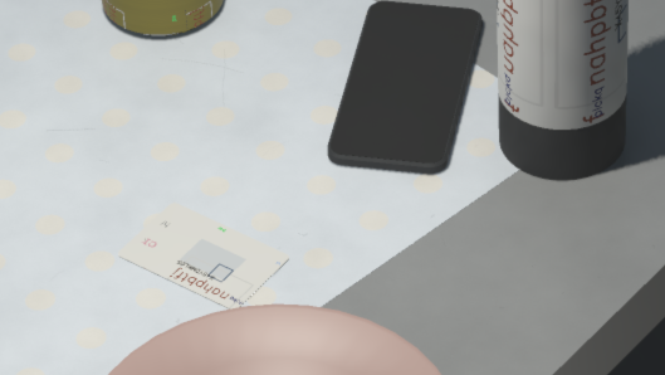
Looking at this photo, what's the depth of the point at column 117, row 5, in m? 2.1
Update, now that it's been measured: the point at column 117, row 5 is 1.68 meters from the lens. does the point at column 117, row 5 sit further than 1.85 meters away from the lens No.
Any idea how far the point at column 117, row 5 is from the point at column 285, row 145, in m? 0.12
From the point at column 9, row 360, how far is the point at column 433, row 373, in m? 0.19
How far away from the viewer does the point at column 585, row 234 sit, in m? 1.57
